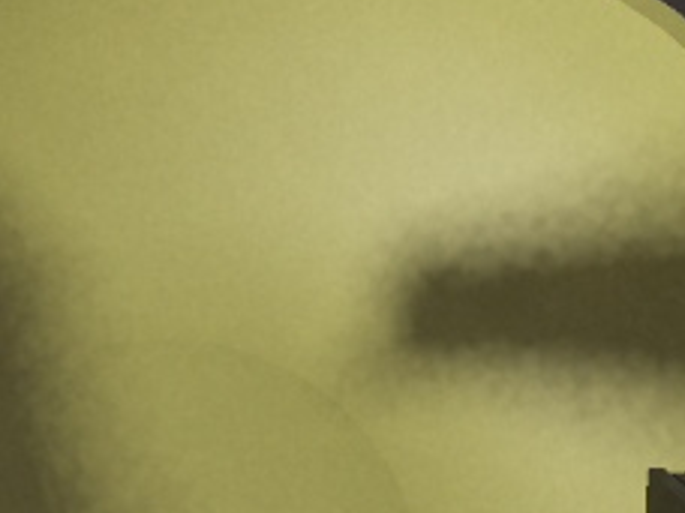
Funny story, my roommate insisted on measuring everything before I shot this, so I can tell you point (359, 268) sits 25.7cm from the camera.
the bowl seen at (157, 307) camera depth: 25.3cm.
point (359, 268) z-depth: 25.7cm.
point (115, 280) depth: 25.4cm.
